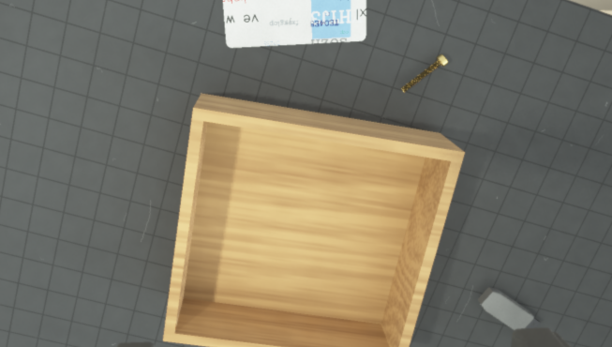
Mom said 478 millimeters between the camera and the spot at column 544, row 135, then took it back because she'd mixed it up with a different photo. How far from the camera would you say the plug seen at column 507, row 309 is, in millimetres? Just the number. 400
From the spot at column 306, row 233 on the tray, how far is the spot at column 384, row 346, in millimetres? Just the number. 94
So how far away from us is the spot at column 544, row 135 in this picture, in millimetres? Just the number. 370
